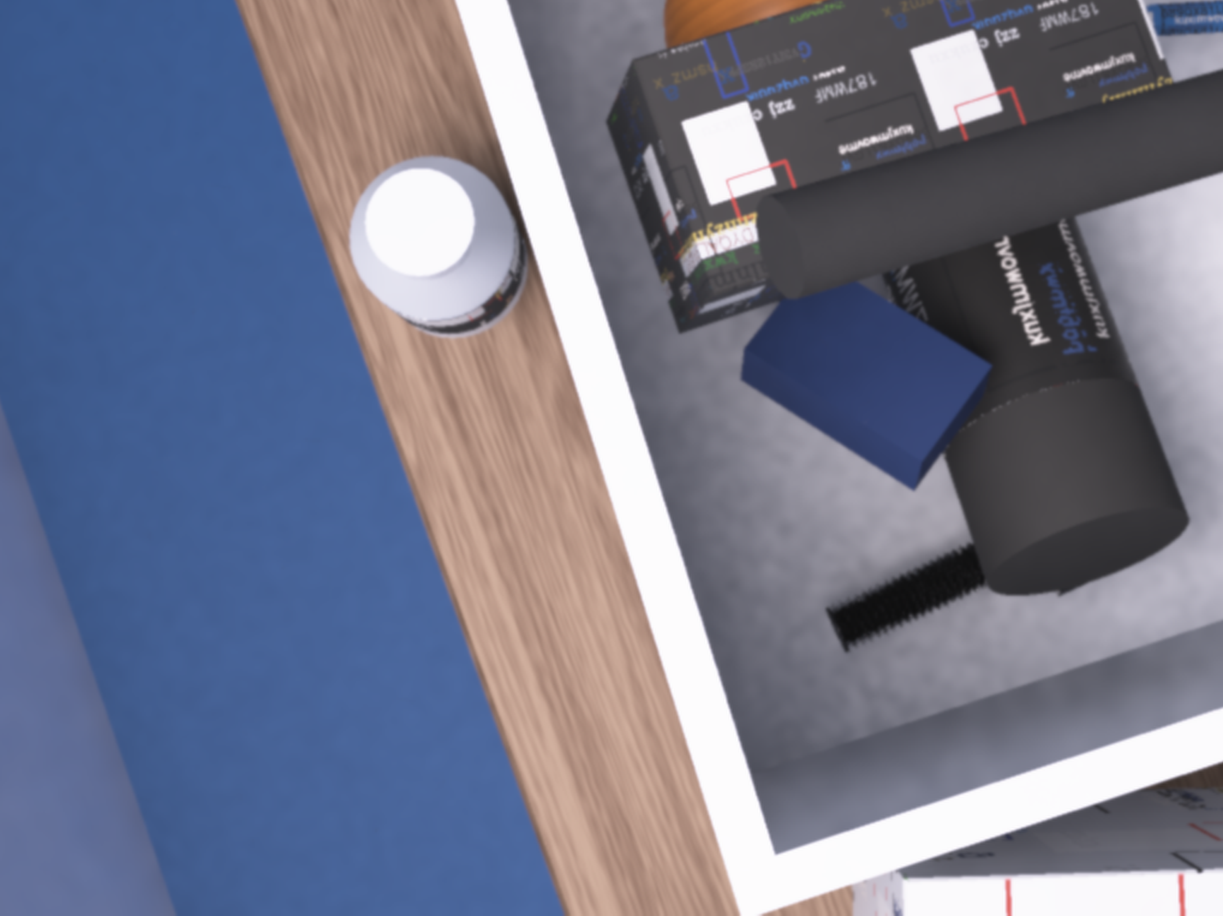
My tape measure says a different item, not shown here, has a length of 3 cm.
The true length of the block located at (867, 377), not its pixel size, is 6 cm.
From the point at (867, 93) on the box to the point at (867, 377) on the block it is 9 cm.
